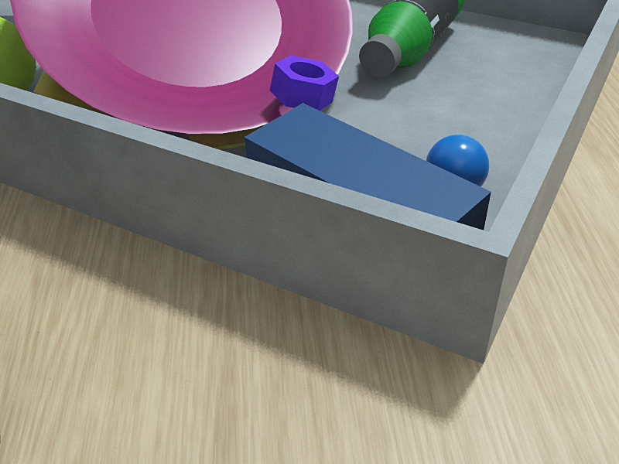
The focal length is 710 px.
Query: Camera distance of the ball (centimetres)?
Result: 42.8
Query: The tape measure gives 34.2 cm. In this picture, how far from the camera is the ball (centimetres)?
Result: 34.2
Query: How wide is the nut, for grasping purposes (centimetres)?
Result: 3.4
